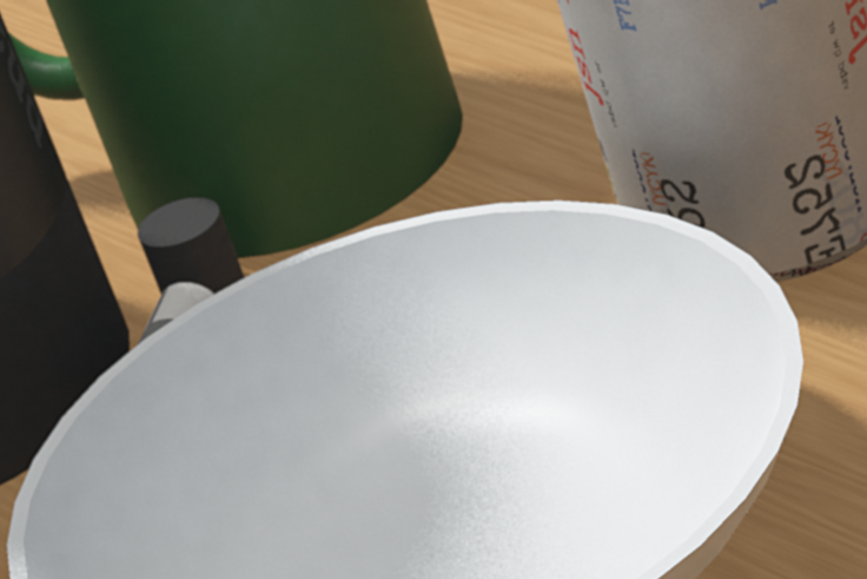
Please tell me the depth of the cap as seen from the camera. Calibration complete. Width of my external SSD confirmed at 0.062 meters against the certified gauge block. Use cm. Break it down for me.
Physical size ~ 1.7 cm
Endpoints: (149, 265), (228, 235)
Size in pixels = sqrt((228 - 149)**2 + (265 - 235)**2) = 85 px
Focal length ~ 3280 px
Depth = focal length * physical size / size in pixels = 3280 * 1.7 / 85 = 65.6 cm
